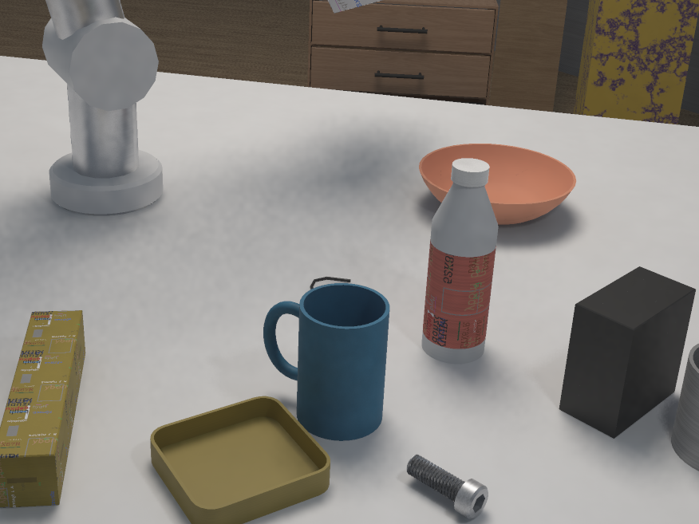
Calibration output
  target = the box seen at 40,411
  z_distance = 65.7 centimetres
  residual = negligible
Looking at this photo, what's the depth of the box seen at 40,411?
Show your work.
Depth ~ 65.7 cm (your figure)
No estimate is needed, so the answer is 65.7 cm.
